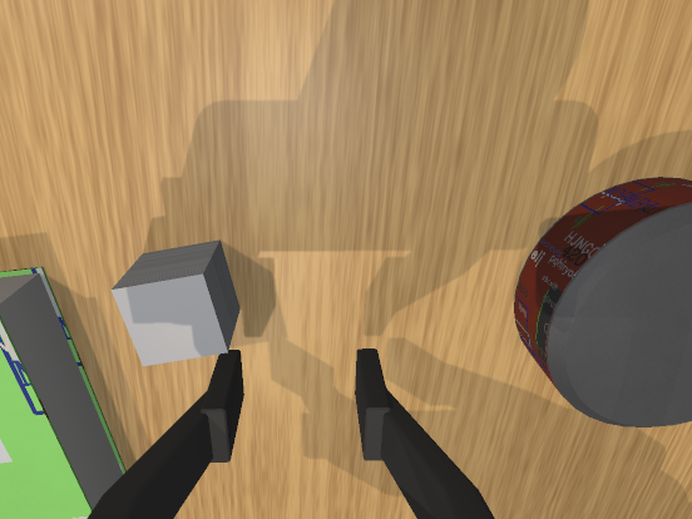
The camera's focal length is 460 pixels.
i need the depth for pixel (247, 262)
166 millimeters.
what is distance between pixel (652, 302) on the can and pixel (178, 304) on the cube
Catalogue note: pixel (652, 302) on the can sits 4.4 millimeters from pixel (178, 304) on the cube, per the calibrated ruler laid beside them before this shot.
Roughly 145 millimeters. The 4.4 millimeters figure must have the wrong number or unit.
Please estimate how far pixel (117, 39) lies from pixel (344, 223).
91 millimeters.
